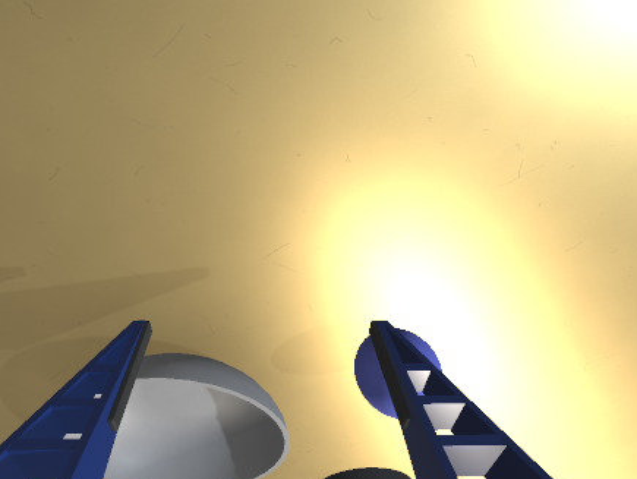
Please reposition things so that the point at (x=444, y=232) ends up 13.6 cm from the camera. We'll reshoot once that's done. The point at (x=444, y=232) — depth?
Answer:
It's 16.3 cm away.
